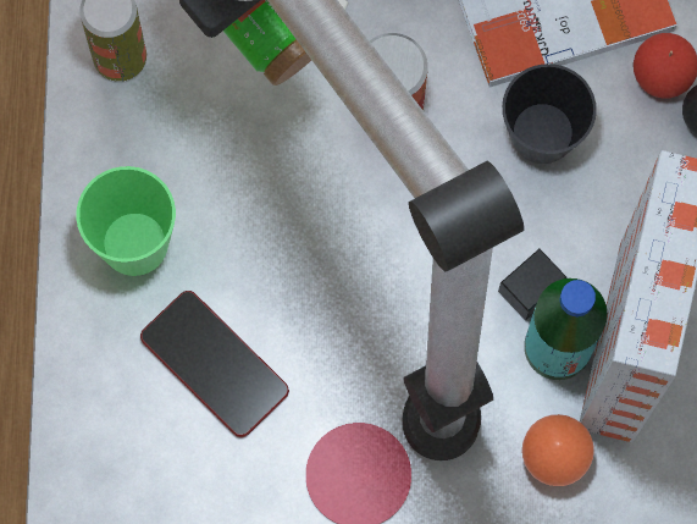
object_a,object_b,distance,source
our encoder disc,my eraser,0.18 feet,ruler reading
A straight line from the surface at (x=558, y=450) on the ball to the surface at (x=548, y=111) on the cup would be 1.2 feet long.
